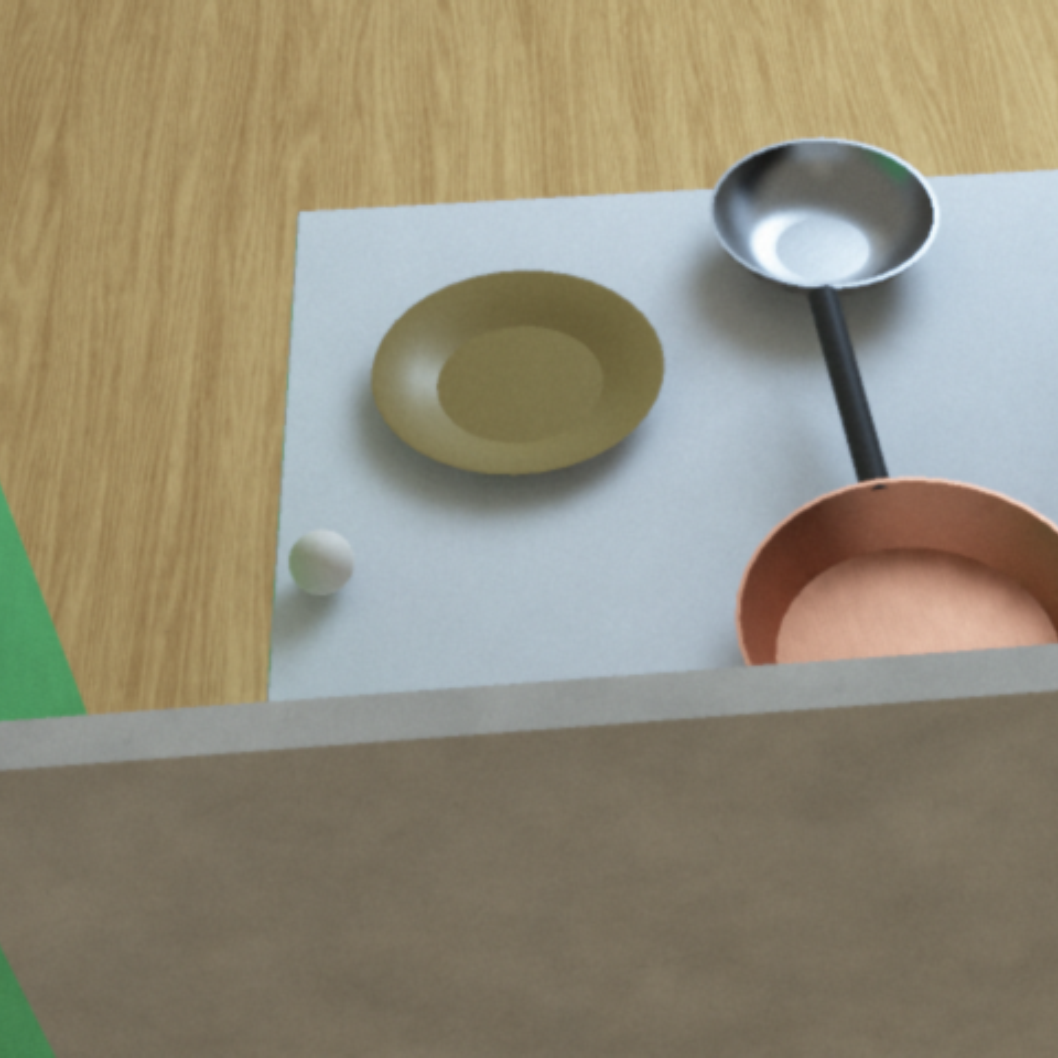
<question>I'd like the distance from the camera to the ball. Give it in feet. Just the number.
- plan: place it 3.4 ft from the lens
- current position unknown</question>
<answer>4.5</answer>
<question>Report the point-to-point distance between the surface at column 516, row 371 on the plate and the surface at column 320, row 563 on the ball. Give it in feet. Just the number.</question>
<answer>0.8</answer>
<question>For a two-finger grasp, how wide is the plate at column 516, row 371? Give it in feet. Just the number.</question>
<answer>0.7</answer>
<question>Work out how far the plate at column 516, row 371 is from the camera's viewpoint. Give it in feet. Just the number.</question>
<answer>5</answer>
